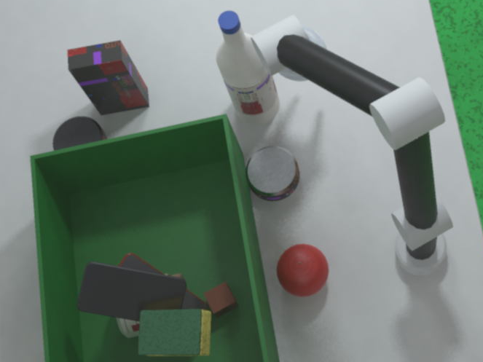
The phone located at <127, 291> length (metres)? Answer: 0.14 metres
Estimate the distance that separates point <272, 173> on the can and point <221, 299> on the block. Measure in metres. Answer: 0.21 metres
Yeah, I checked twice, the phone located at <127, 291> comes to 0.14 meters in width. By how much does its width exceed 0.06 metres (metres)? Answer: 0.08 metres
